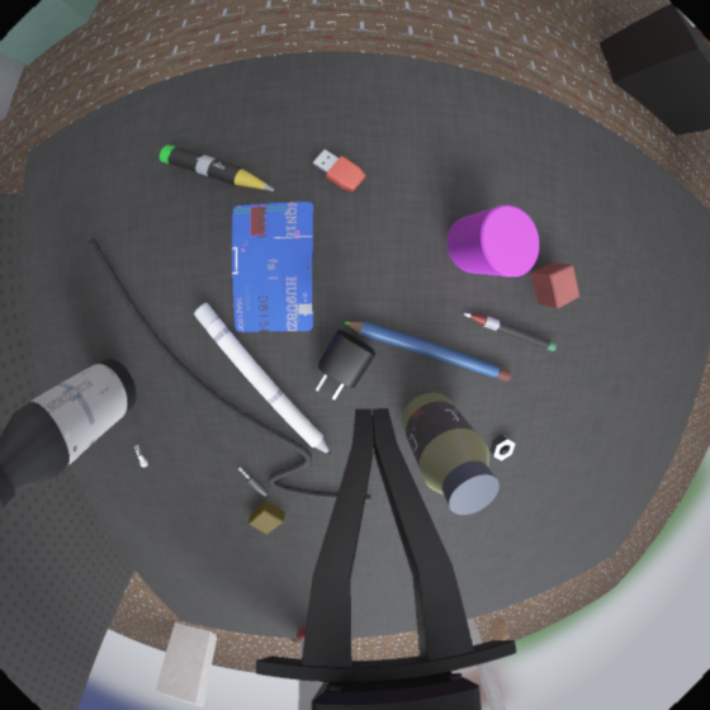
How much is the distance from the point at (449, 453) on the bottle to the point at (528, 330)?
12.8 centimetres

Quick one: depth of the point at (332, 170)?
15.7 centimetres

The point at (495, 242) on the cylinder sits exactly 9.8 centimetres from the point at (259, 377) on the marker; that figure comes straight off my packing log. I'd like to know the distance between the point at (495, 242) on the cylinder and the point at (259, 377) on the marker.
9.8 centimetres

